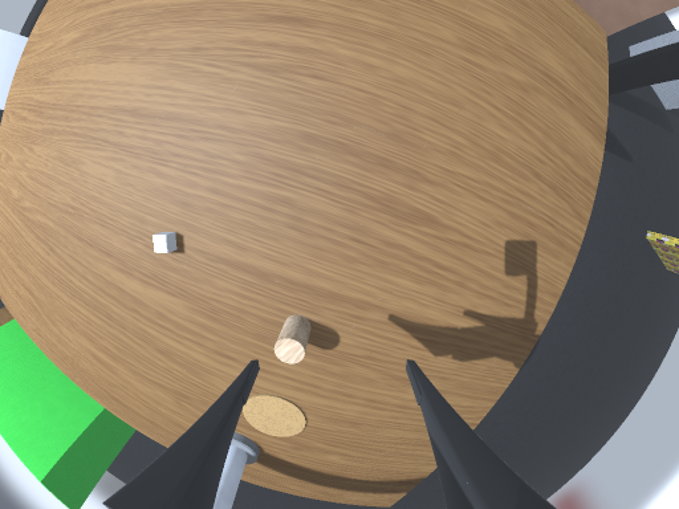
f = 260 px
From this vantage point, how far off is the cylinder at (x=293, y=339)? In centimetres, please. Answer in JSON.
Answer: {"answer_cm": 26}
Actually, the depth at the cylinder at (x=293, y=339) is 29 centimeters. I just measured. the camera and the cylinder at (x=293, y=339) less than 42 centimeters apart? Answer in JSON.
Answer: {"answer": true}
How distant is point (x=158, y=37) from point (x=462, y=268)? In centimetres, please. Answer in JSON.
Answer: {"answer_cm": 60}
